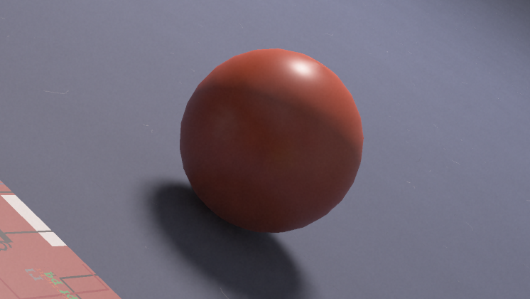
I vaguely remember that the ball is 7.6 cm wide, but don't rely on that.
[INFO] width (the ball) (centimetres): 5.6
